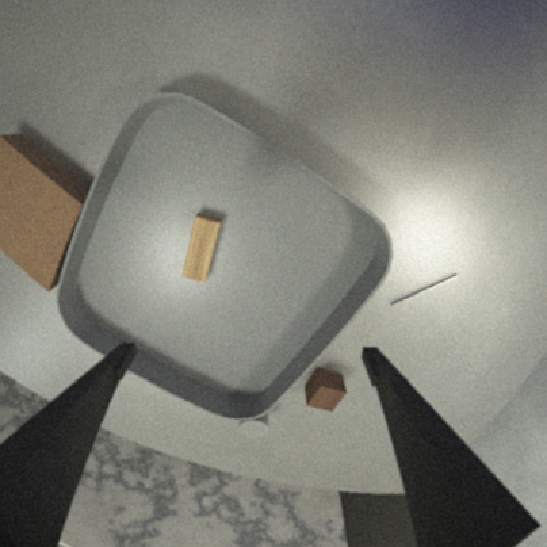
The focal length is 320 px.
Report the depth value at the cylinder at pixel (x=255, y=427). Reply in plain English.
Its depth is about 29.1cm.
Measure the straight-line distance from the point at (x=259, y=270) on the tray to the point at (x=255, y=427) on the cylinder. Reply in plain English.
Straight line: 15.9cm.
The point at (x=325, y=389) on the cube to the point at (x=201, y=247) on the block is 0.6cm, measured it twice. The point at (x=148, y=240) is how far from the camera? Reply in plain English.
The point at (x=148, y=240) sits about 24.4cm away.
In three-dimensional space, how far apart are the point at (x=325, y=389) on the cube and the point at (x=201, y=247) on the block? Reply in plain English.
Roughly 16.4cm. The 0.6cm figure must have the wrong number or unit.
